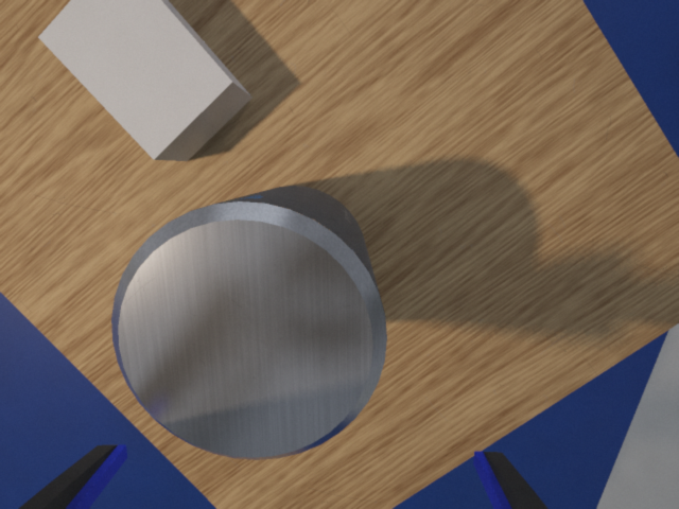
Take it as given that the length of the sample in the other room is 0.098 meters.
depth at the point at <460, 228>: 0.207 meters
